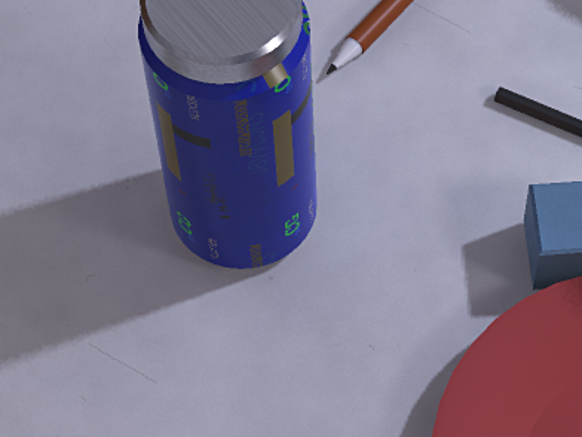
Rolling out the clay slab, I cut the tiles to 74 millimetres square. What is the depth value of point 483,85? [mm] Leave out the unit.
833

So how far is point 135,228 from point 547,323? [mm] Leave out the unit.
173

